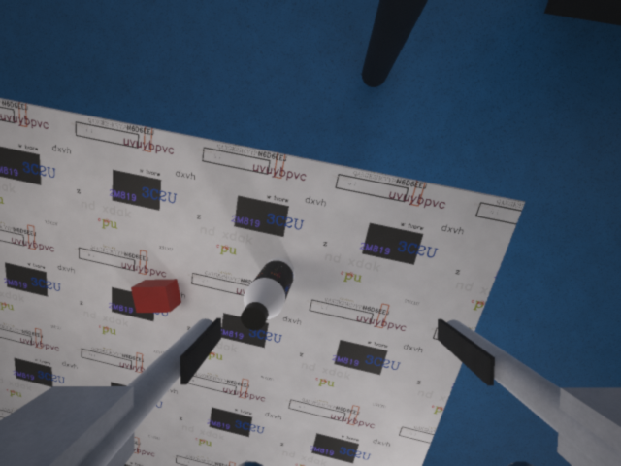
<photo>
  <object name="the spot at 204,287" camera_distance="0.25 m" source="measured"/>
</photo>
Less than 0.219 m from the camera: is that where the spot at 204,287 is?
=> Nope
